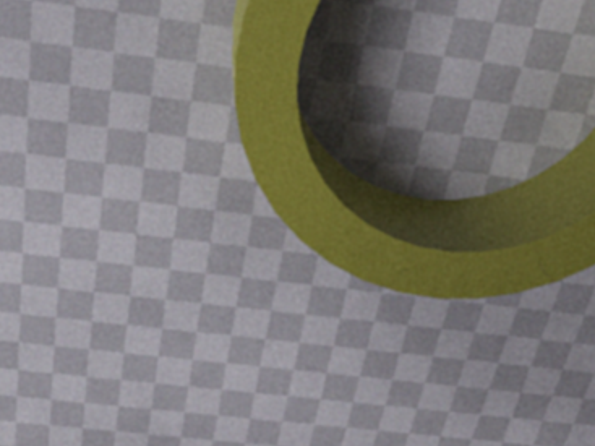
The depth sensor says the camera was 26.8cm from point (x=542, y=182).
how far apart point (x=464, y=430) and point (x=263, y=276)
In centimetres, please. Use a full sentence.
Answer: The segment joining point (x=464, y=430) and point (x=263, y=276) has a length of 9.4cm.
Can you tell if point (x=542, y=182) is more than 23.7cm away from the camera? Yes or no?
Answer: Yes.
